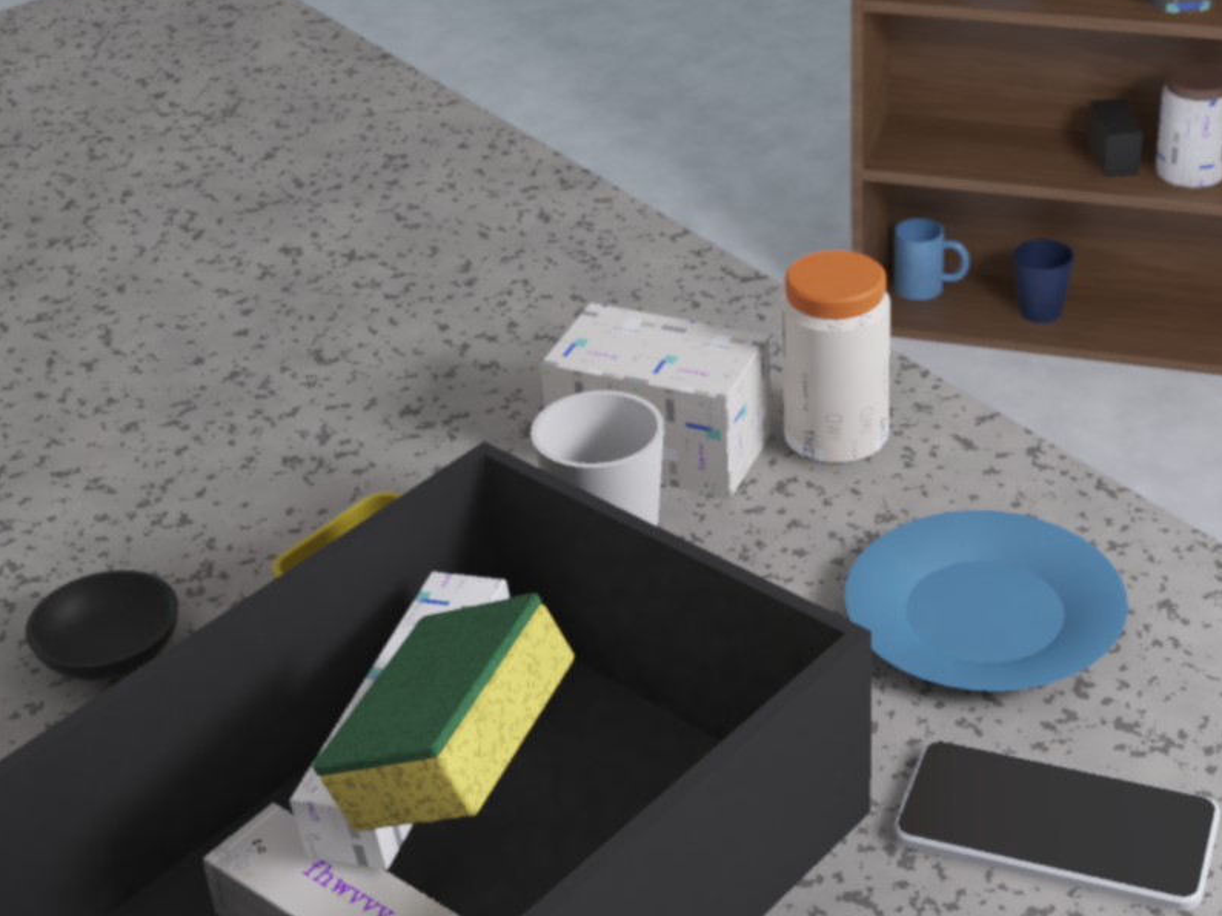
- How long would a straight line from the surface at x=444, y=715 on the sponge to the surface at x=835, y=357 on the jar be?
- Somewhere around 42.2 centimeters.
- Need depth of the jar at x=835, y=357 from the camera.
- Depth: 127 centimeters.
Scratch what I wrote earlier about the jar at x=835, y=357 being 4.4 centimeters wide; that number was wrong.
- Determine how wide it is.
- About 6.3 centimeters across.
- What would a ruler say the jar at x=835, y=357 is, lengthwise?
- Roughly 13.2 centimeters at its longest.
